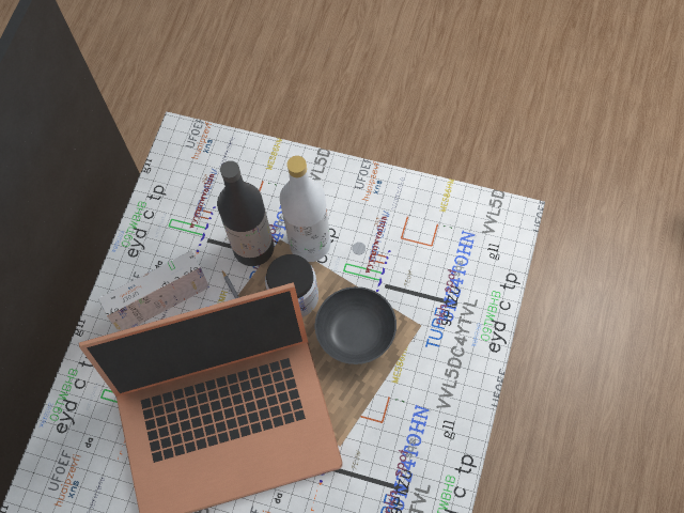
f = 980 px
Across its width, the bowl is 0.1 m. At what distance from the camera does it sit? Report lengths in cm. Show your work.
Real size ≈ 10.0 cm, as given
Opposite edges: (315, 325), (395, 325)
Apparent size = 395 − 315 = 80 px
Depth = focal length × real size ÷ apparent size = 980 × 10.0 ÷ 80 = 122.5 cm
